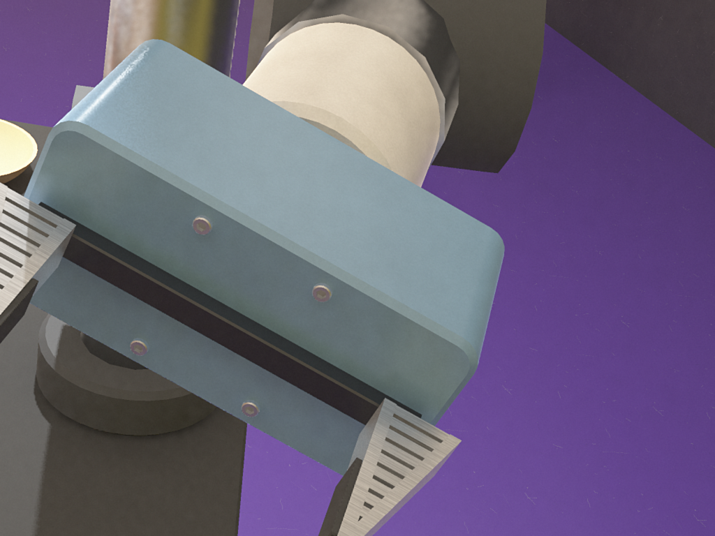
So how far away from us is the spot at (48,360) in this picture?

about 743 millimetres

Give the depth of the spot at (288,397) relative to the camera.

about 322 millimetres

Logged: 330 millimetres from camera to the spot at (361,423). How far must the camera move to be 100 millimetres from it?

230 millimetres

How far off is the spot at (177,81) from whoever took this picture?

about 338 millimetres

